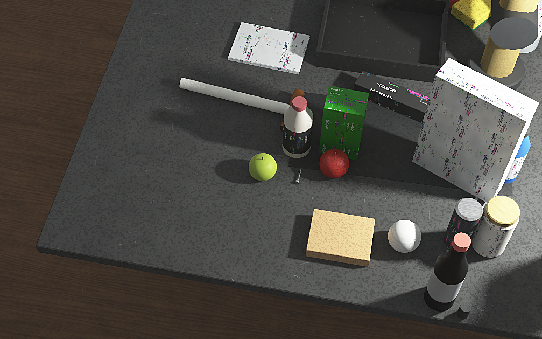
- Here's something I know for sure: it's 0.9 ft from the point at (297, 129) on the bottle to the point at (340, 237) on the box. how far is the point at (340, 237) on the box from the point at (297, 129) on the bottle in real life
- 0.9 ft.
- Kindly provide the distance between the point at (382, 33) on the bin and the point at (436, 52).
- Approximately 0.5 ft.
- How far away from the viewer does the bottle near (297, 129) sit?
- Approximately 6.5 ft.
